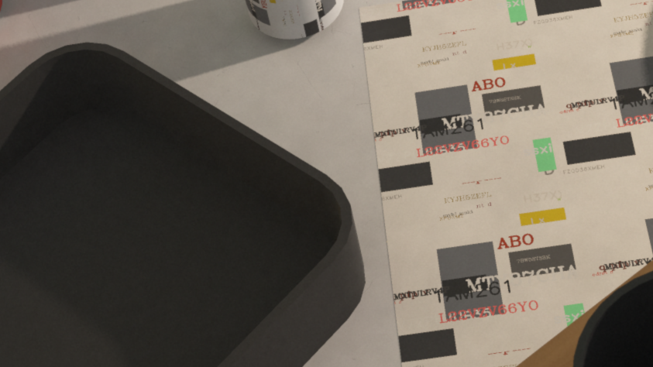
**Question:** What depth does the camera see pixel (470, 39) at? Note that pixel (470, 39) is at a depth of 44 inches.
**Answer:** 44 inches.

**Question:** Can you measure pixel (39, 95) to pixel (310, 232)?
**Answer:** 7.2 inches.

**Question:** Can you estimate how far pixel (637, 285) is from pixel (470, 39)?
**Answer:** 21.5 inches.

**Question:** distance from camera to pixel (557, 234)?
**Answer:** 40.3 inches.

